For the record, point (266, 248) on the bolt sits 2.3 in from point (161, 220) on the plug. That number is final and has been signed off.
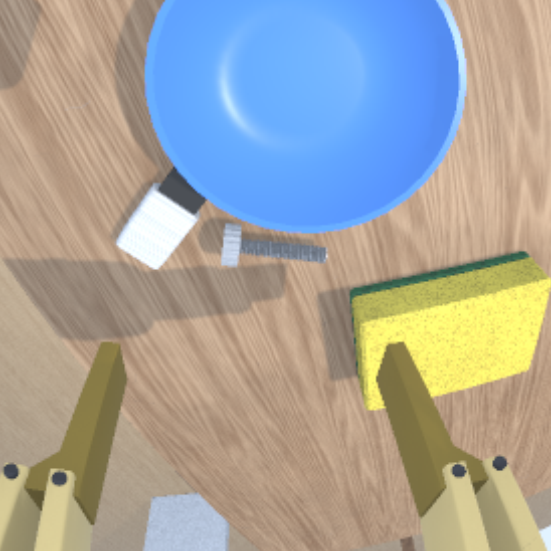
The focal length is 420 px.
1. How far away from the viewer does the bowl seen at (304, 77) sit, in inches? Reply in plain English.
In camera coordinates, the bowl seen at (304, 77) has a depth of 7.3 in.
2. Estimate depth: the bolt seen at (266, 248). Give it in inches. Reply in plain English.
The camera sees the bolt seen at (266, 248) at a depth of 9 in.
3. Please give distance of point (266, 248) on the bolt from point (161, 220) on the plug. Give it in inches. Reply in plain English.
As the crow flies, point (266, 248) on the bolt to point (161, 220) on the plug is 2.3 in.
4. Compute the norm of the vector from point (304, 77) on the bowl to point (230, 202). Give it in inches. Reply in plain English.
Measured point to point, point (304, 77) on the bowl and point (230, 202) are 2.8 in apart.
